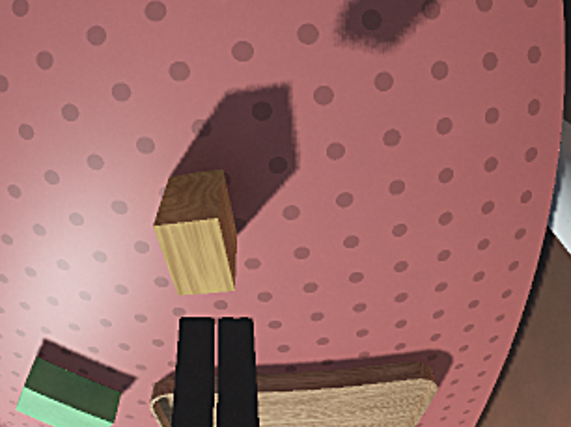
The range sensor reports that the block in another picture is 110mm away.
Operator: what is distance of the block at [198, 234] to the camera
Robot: Its depth is about 158mm.
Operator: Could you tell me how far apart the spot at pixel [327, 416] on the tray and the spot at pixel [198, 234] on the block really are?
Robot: About 269mm apart.
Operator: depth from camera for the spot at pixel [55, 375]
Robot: 271mm.
